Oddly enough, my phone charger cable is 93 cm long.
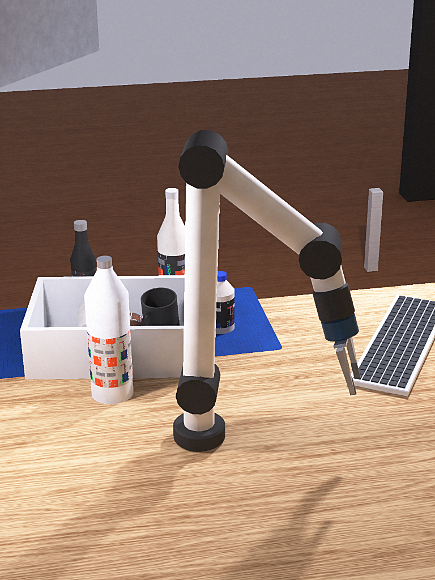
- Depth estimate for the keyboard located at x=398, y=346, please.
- 228 cm
